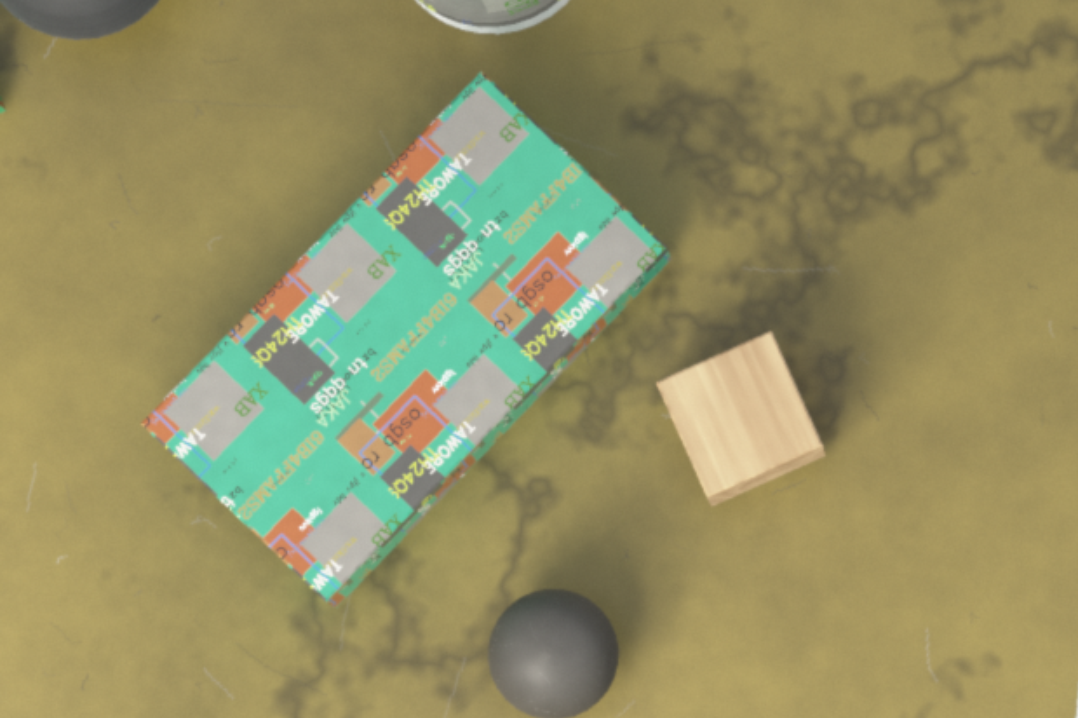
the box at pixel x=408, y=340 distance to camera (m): 2.08
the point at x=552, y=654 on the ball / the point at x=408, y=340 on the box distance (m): 0.11
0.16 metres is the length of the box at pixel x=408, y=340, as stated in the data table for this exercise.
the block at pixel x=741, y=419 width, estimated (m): 0.04
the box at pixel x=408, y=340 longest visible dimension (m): 0.16
